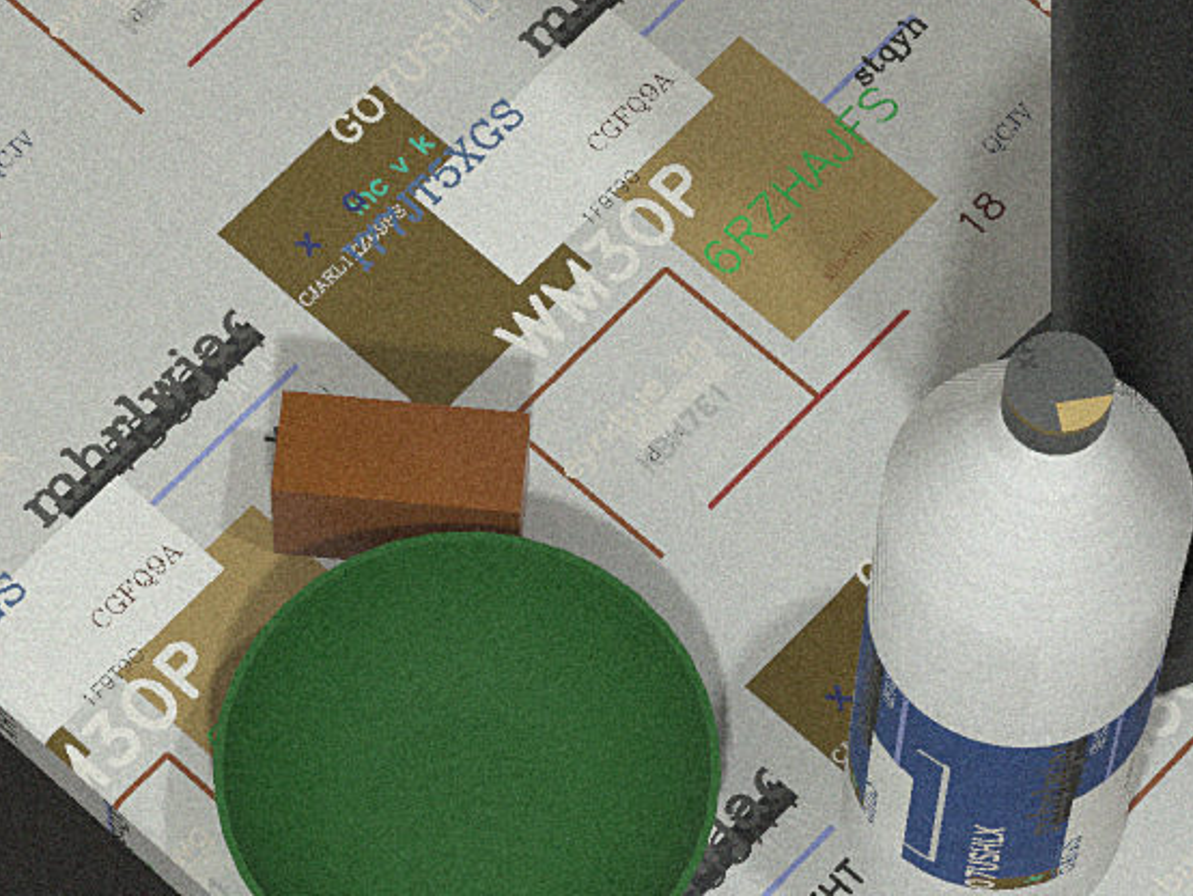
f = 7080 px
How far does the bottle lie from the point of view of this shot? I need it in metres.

It's roughly 2 meters from the lens.

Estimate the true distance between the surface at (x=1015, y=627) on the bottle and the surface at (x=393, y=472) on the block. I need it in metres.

That's roughly 0.3 meters.

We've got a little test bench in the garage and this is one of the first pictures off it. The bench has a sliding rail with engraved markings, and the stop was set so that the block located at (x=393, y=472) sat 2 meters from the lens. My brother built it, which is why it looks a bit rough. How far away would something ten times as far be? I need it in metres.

Going by the figure you gave, it's 20 meters.

